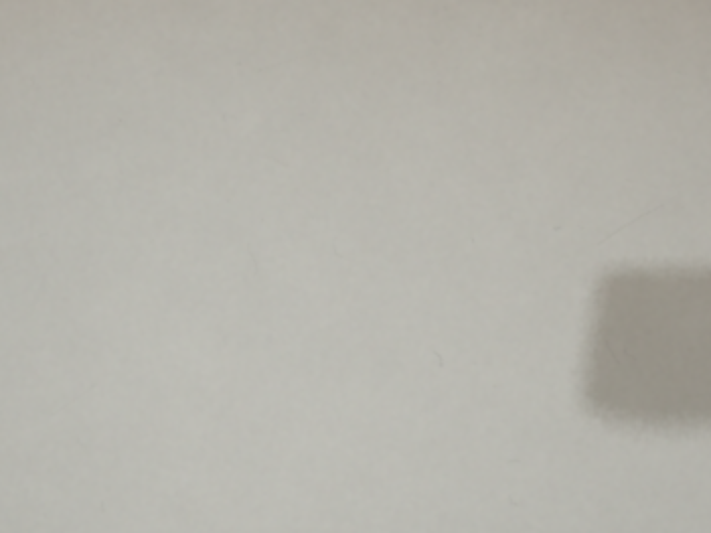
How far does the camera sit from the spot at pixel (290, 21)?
17.8 inches
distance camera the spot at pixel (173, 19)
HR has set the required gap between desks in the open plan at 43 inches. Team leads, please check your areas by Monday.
18.4 inches
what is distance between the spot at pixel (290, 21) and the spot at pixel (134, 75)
4.3 inches
